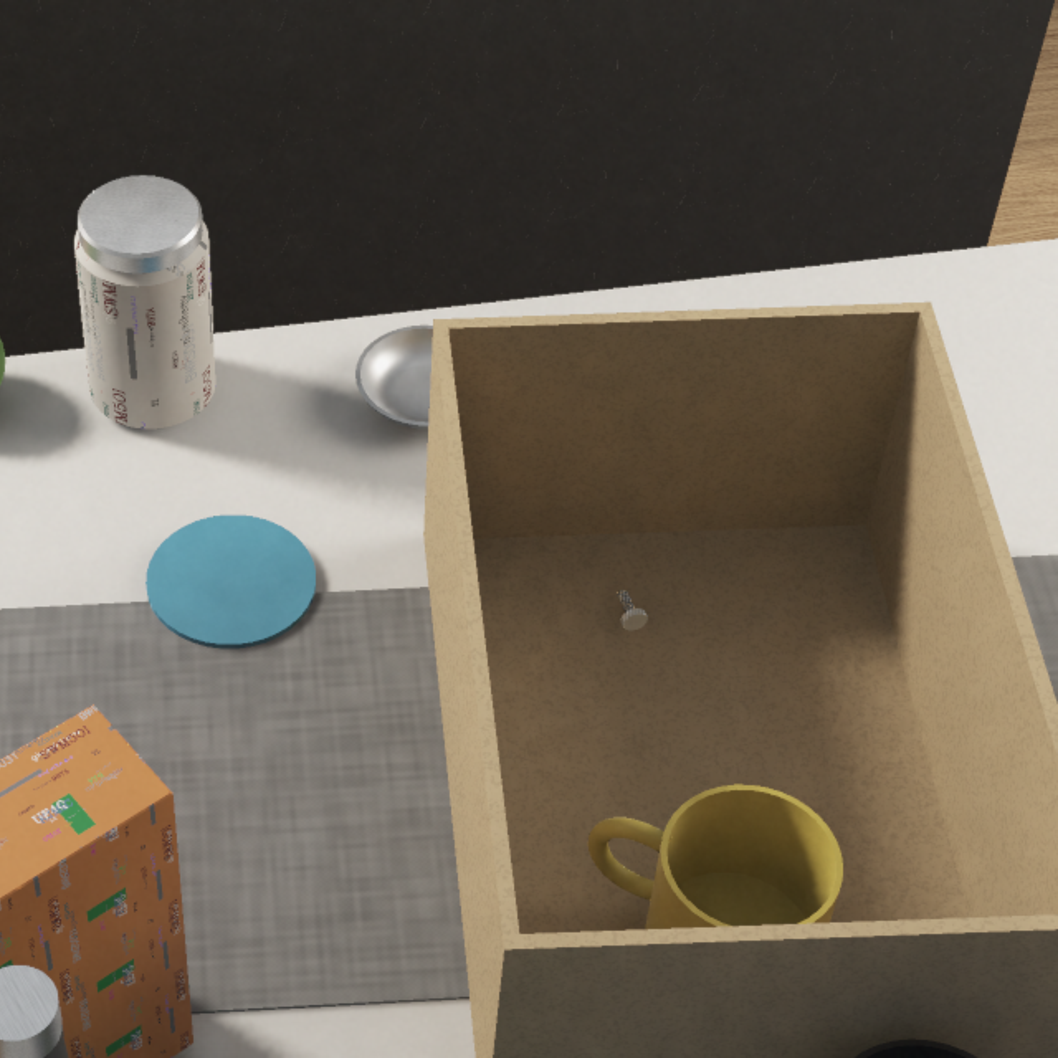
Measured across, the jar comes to 7 centimetres.
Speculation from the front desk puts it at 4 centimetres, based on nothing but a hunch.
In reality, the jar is 7 centimetres wide.
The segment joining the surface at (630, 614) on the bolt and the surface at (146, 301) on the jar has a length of 32 centimetres.
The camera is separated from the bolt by 131 centimetres.
